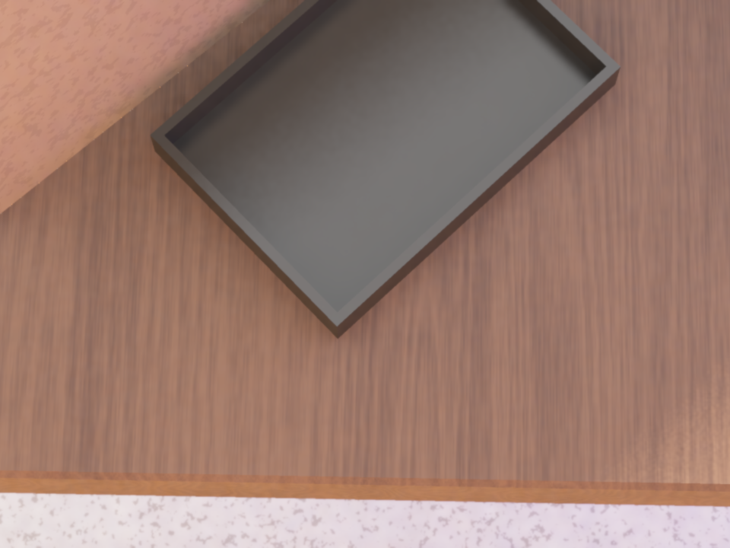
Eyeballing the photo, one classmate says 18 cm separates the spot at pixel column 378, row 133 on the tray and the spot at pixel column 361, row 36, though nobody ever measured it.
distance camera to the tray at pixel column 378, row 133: 66 cm.
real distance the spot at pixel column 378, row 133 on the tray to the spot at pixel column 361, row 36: 3 cm.
